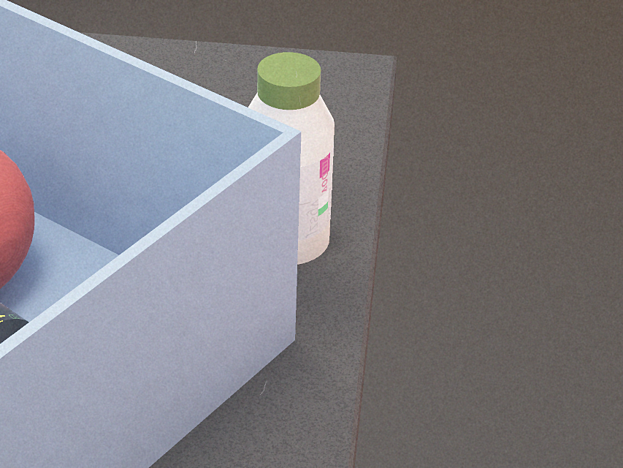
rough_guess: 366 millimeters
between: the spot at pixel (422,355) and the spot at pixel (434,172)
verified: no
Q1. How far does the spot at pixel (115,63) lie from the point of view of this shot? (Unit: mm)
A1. 852

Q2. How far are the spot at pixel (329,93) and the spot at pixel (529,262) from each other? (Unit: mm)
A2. 1043

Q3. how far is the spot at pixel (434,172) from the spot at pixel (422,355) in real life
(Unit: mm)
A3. 324

